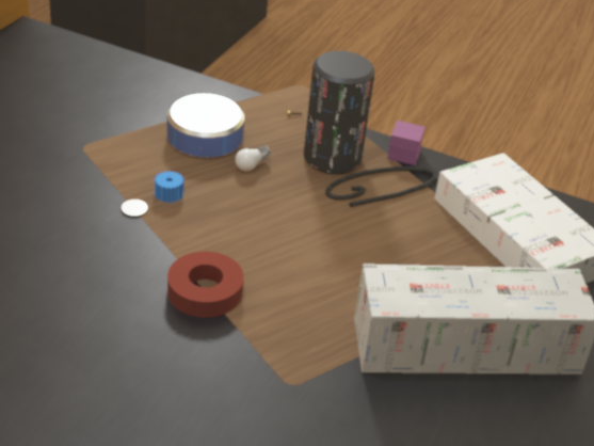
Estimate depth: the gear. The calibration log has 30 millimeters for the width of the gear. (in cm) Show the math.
True size ≈ 3.0 cm (given)
Endpoints: (155, 186), (182, 186)
Size in the image = 182 - 155 = 27 px
Focal length ≈ 1030 px
Distance = focal length × true size / size in the image = 1030 × 3.0 / 27 = 114.4 cm
